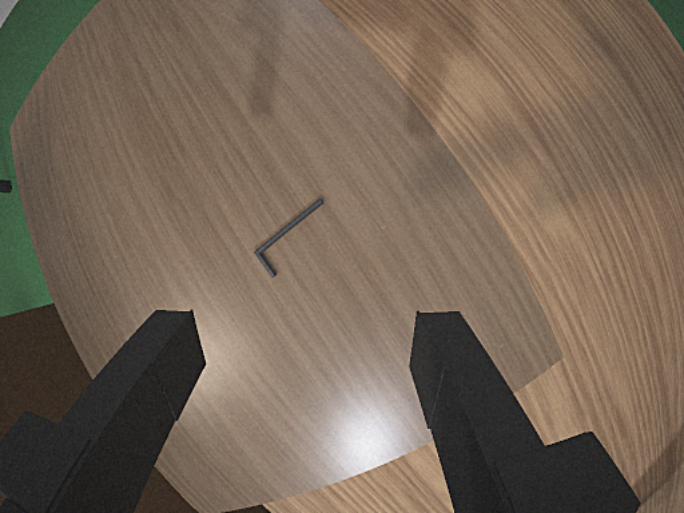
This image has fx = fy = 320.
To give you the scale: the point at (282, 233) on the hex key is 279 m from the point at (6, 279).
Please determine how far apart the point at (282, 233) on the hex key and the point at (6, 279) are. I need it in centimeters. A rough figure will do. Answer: That 279 m doesn't fit this picture. I'd estimate 279 cm.
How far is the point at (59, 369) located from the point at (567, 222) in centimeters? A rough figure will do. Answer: 68 cm
